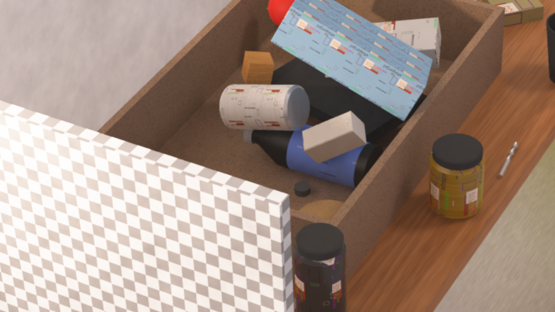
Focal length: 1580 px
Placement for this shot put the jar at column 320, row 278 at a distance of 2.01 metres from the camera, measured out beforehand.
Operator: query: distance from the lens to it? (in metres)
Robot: 2.01 metres
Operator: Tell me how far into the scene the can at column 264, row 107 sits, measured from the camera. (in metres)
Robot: 2.28 metres
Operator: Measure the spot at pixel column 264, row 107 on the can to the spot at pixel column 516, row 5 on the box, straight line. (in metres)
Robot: 0.59 metres
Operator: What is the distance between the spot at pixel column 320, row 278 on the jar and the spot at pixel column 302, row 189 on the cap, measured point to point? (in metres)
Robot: 0.31 metres
